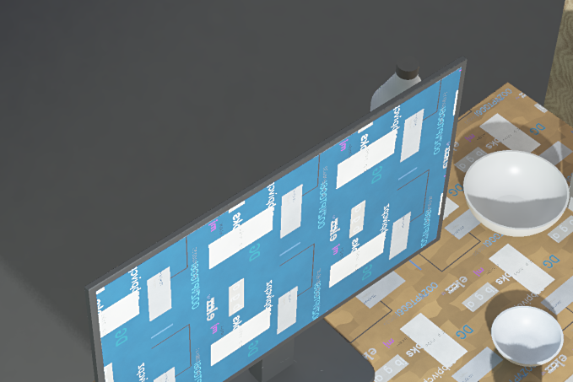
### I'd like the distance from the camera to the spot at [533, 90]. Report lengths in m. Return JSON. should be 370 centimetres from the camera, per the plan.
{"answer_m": 3.58}

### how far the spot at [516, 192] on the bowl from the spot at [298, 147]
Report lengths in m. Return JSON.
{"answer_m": 1.08}

